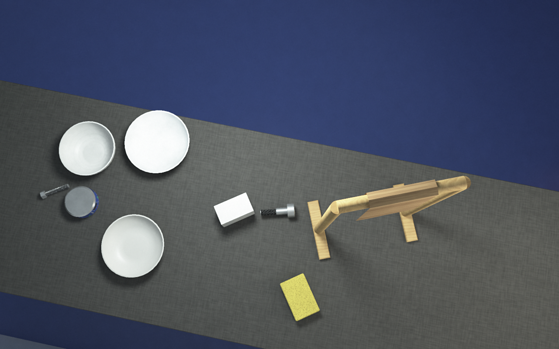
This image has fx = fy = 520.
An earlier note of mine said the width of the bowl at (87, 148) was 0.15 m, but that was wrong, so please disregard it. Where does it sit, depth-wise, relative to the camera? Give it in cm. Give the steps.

Physical size ≈ 14.8 cm
Edge pixels: (59, 148), (115, 148)
Size in pixels = 115 − 59 = 56 px
Distance = focal length × physical size / size in pixels = 520 × 14.8 / 56 = 137.4 cm
